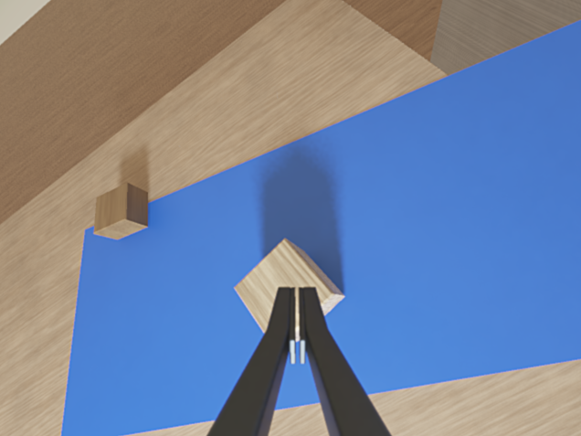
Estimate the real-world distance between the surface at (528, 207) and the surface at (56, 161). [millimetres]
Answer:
around 2404 mm
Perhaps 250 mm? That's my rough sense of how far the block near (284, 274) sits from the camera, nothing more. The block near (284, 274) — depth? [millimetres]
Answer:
around 178 mm
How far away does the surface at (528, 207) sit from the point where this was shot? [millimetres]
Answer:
around 189 mm
